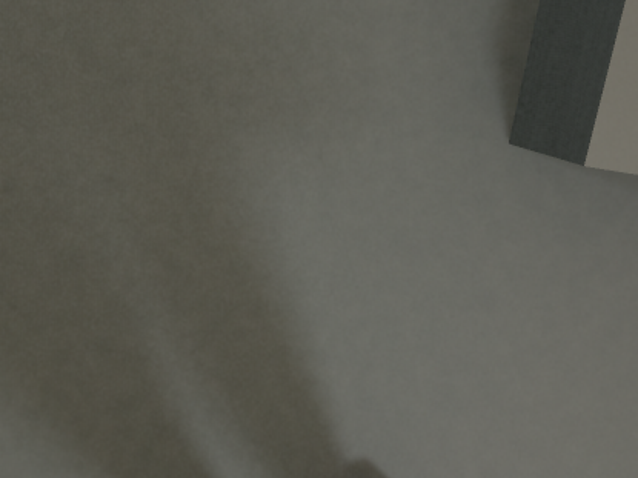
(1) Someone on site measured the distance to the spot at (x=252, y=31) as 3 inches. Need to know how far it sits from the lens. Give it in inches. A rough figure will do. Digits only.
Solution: 3
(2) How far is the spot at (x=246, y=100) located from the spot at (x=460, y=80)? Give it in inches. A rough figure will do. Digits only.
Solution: 1
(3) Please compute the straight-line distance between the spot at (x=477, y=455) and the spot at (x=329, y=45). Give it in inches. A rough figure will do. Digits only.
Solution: 2
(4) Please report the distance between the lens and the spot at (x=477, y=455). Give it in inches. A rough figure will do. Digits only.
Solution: 4
